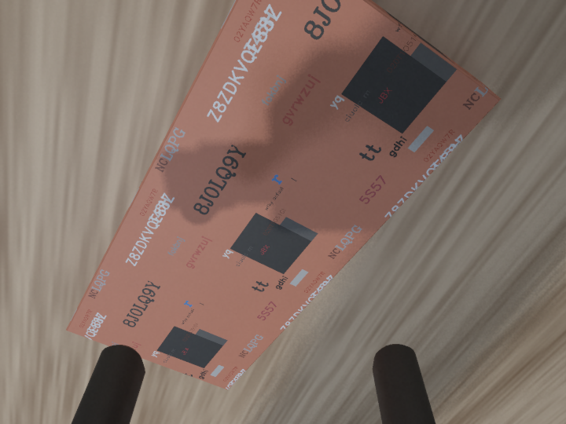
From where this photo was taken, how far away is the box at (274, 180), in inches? 6.5 inches
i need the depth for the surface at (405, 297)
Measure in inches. 9 inches
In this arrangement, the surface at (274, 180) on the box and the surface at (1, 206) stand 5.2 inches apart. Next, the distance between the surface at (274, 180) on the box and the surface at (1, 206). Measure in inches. 5.2 inches
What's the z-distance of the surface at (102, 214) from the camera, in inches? 8 inches
